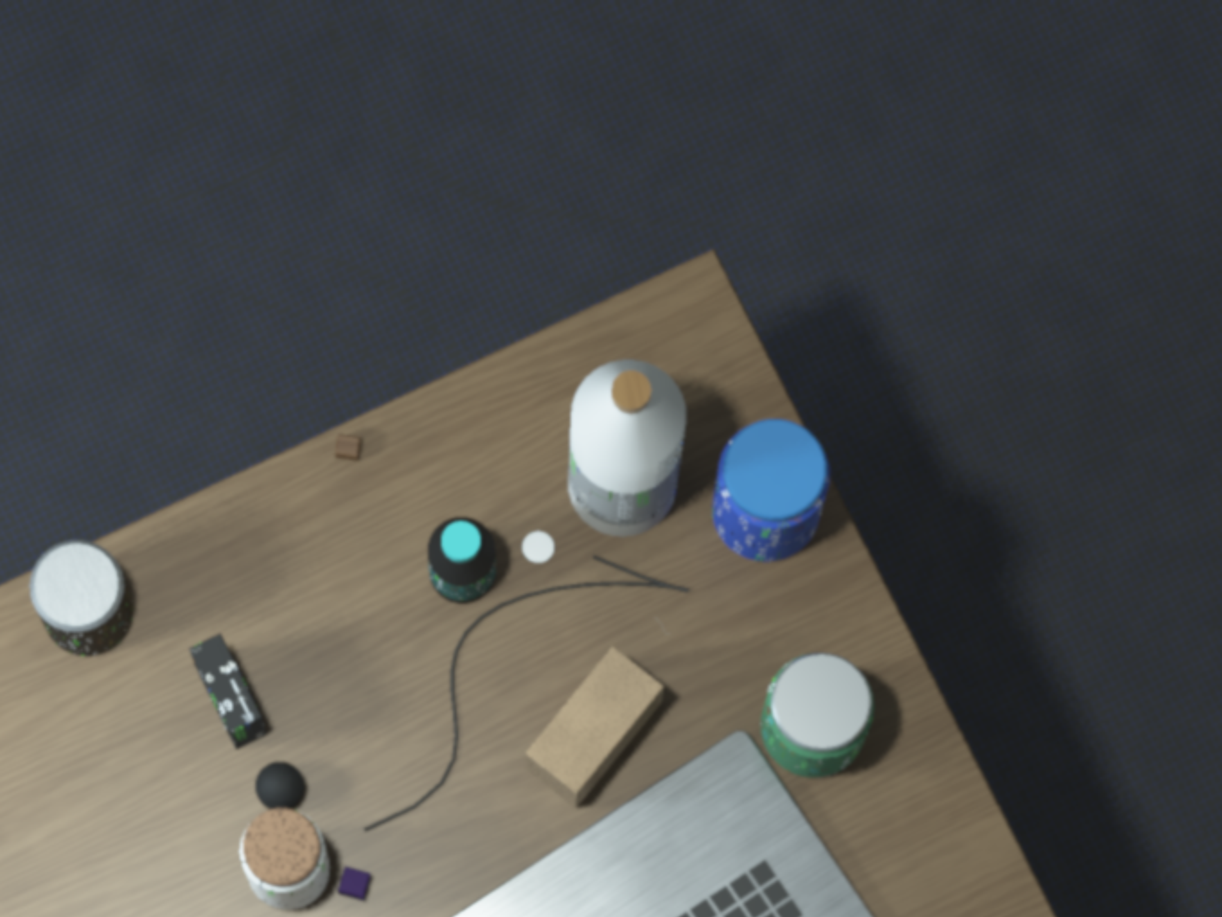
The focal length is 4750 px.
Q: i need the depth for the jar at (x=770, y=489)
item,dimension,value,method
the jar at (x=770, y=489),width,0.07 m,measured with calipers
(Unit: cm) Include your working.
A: Actual size = 7.0 cm (your figure)
Edge pixels: (718, 479), (823, 500)
Apparent size = √((823 − 718)² + (500 − 479)²) = 107 px
Depth = focal length × actual size ÷ apparent size = 4750 × 7.0 ÷ 107 = 310.7 cm
